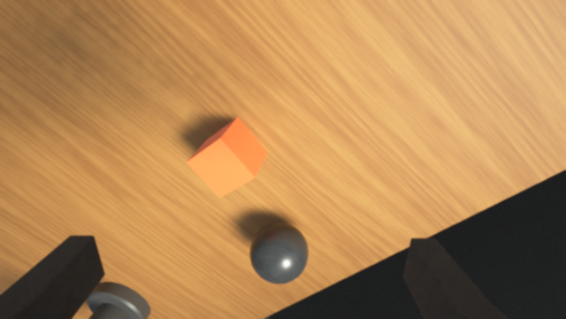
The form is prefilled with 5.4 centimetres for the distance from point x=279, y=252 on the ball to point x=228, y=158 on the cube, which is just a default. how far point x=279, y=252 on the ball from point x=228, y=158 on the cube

about 9.6 centimetres

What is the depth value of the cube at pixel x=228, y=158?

about 22.7 centimetres

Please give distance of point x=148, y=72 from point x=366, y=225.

about 23.8 centimetres

